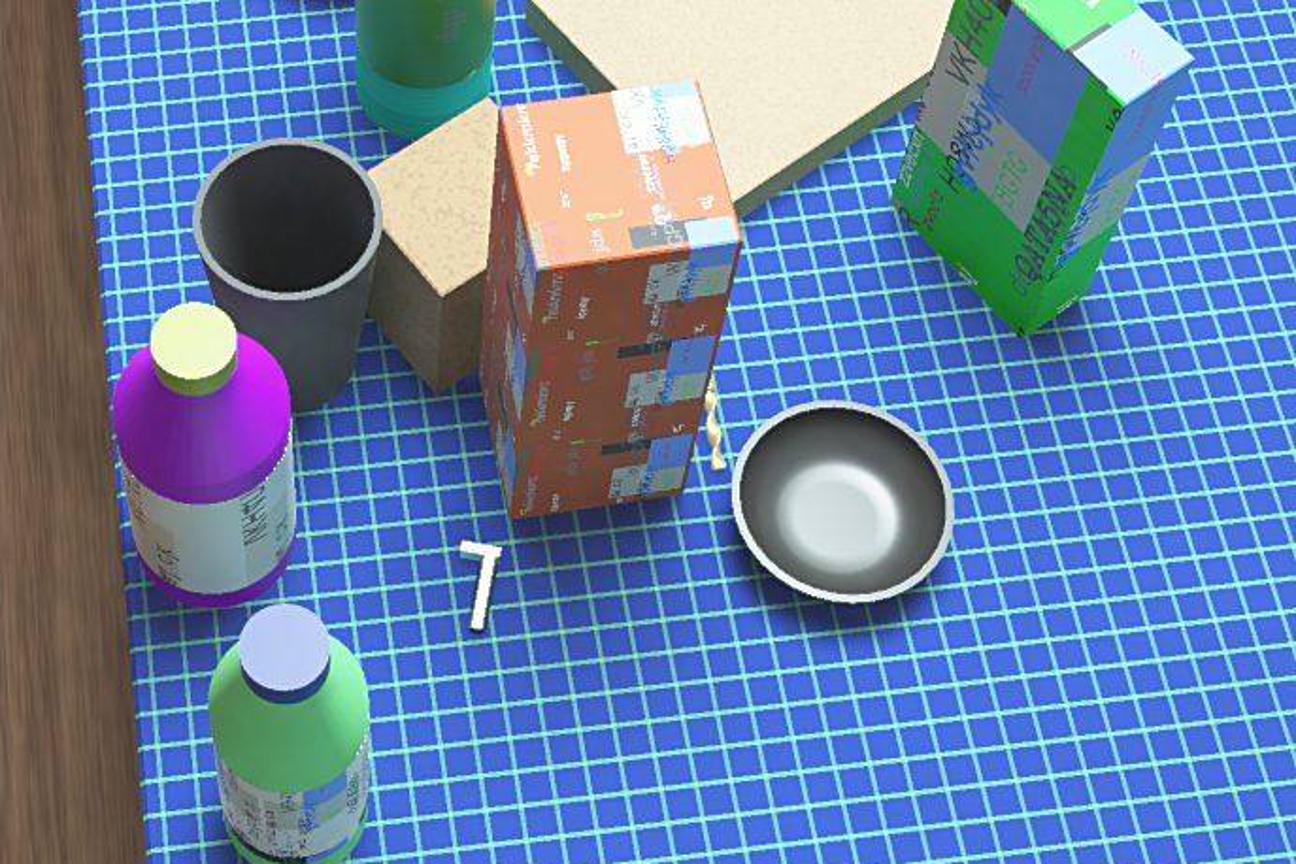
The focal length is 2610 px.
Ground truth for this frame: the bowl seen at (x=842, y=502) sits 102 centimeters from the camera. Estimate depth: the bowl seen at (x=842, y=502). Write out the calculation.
Distance = 102.0 cm (given)
There's nothing to calculate: the depth is 102.0 cm.
